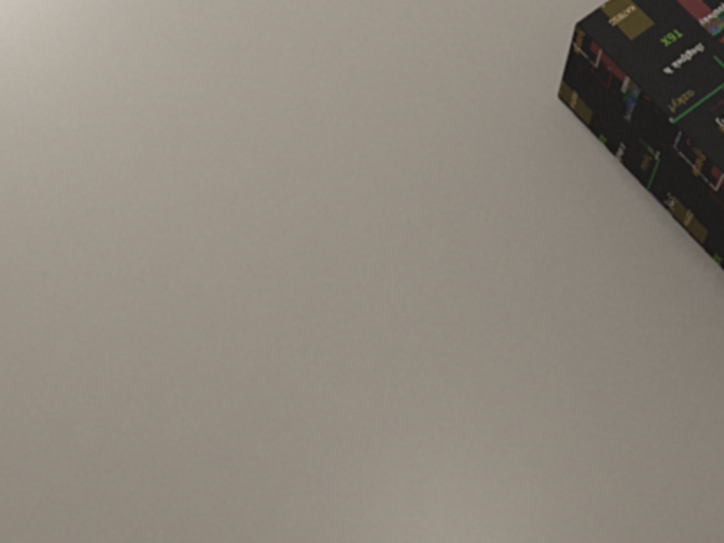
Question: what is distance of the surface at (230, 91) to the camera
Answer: Somewhere near 102.4 cm.

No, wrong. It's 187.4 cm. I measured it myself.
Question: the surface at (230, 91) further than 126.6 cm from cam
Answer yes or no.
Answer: Yes.

